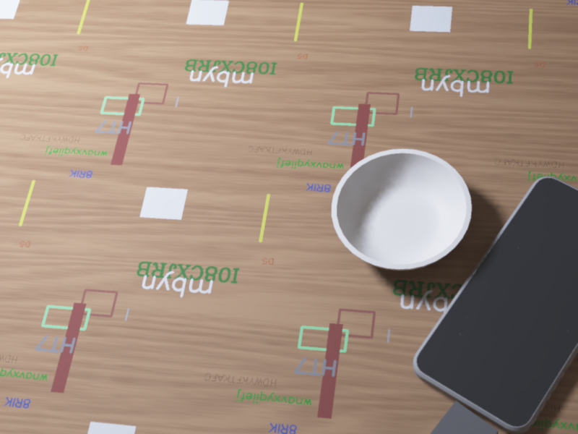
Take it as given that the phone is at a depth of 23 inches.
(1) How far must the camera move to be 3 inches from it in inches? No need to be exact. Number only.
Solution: 20
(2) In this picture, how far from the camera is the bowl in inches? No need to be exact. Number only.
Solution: 25
